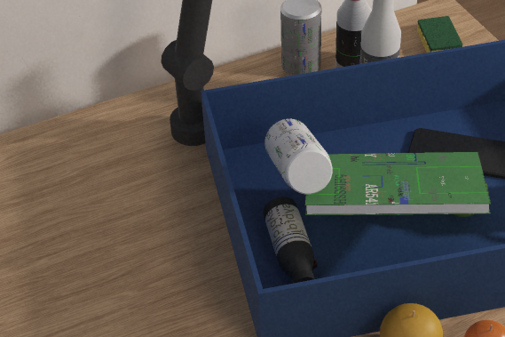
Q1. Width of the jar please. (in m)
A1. Just about 0.06 metres.

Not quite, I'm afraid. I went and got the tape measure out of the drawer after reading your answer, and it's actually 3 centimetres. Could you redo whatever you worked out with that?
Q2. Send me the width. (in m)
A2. 0.03 metres, as you mentioned.

